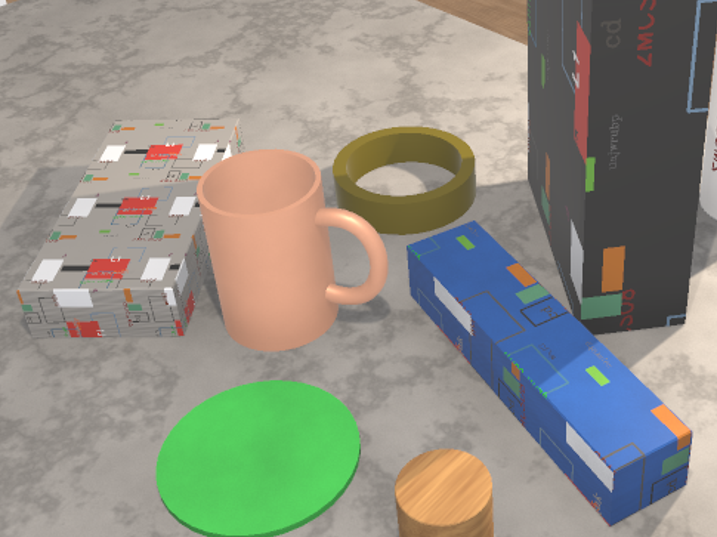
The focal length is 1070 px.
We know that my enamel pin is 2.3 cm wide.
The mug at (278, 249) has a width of 8.9 cm.
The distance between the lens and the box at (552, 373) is 52 cm.
